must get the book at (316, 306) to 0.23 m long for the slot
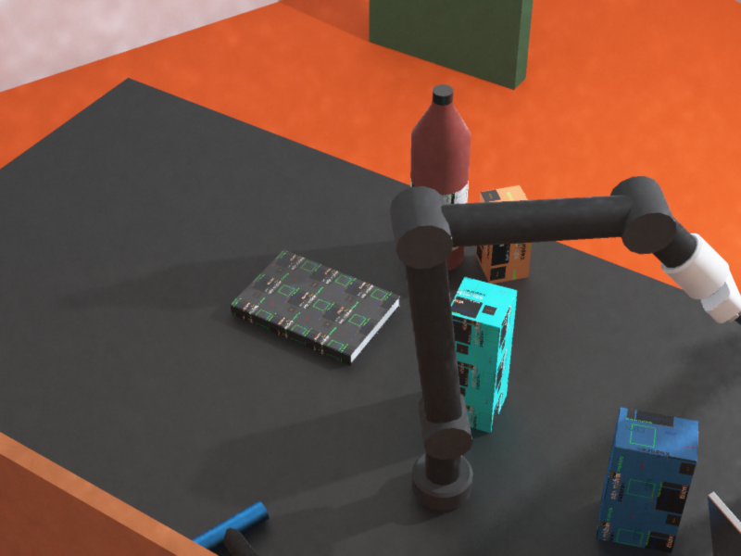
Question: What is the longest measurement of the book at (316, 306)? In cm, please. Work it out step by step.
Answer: Depth ~ 182.7 cm
Edge pixels: (255, 278), (378, 332)
Size in pixels = sqrt((378 - 255)**2 + (332 - 278)**2) = 134 px
Focal length ~ 1210 px
Real size = depth * size in pixels / focal length = 182.7 * 134 / 1210 = 20.2 cm
